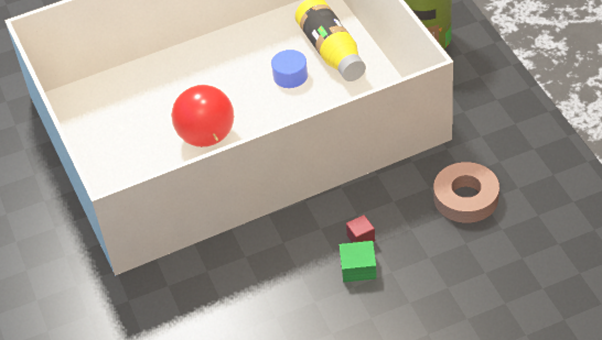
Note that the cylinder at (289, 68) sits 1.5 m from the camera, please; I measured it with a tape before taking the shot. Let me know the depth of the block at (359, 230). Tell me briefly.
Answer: It's 1.3 m away.
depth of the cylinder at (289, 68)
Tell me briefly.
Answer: That's given as 1.5 m.
